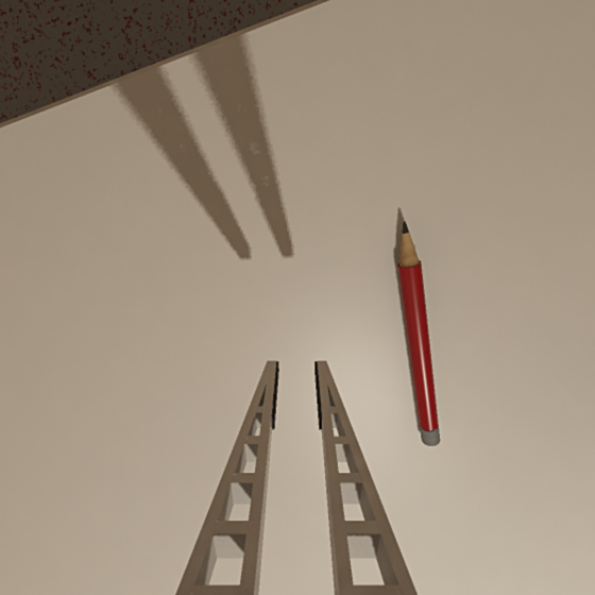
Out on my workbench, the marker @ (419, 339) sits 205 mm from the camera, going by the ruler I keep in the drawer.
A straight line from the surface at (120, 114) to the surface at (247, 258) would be 91 mm long.
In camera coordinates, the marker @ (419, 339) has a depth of 205 mm.
